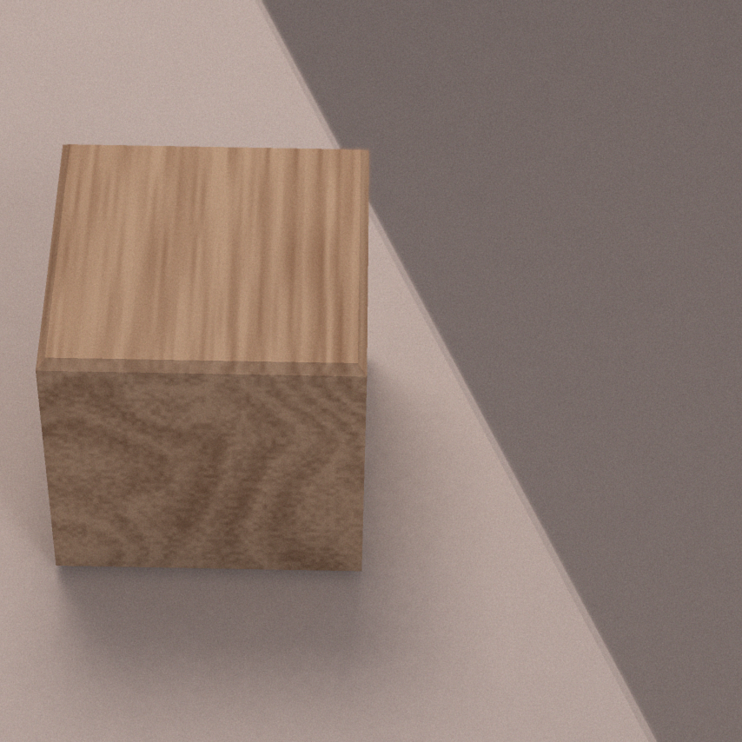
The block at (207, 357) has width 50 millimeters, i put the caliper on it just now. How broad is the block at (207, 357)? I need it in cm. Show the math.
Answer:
Actual span = 5.0 cm (given)
Answer: 5.0 cm
